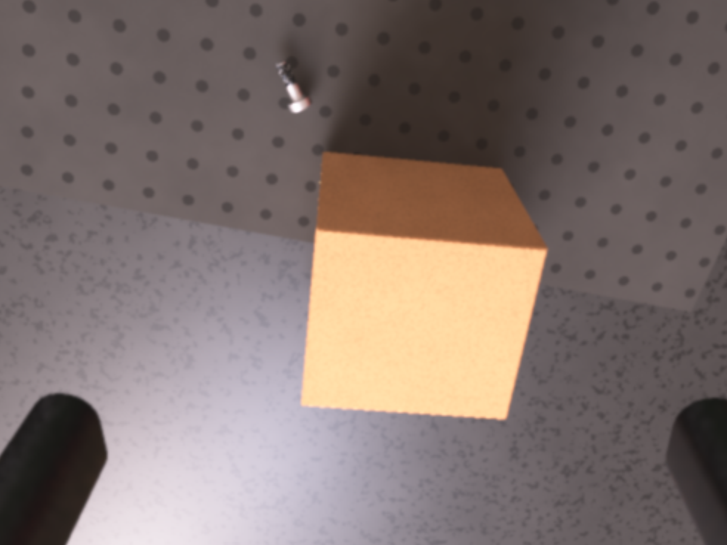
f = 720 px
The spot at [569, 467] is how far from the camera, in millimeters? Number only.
457
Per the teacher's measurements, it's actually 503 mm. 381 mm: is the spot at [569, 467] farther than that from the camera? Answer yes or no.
yes
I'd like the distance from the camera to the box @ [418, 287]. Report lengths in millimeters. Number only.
314
